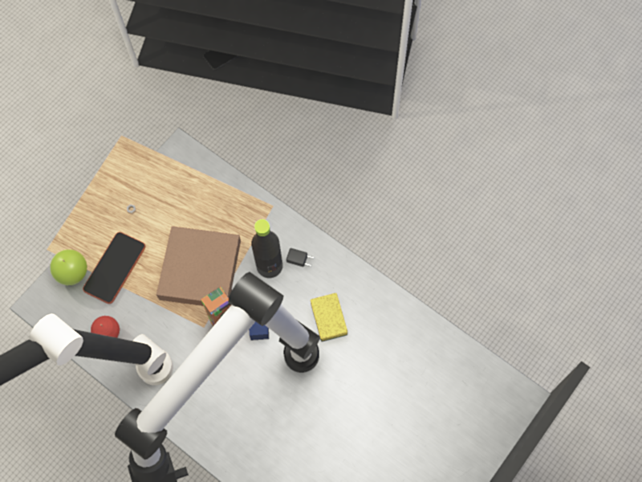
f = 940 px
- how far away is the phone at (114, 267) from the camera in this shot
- 209 centimeters
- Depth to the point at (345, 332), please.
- 201 centimeters
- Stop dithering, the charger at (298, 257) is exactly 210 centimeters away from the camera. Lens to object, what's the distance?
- 210 centimeters
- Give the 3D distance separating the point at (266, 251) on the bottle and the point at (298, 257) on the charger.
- 15 centimeters
